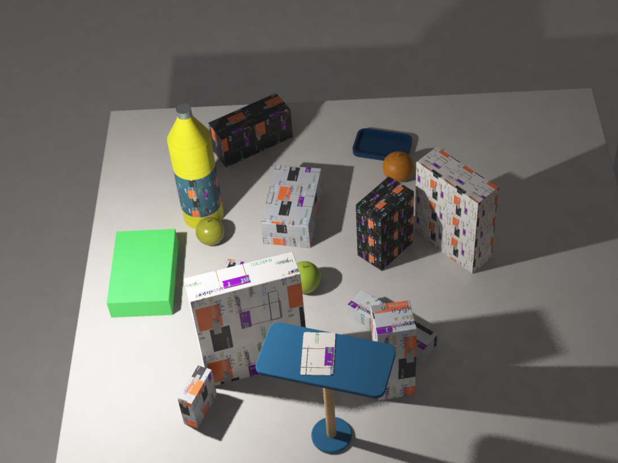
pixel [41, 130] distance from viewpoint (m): 3.8
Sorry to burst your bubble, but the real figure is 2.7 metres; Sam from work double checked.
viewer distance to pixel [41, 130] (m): 2.7
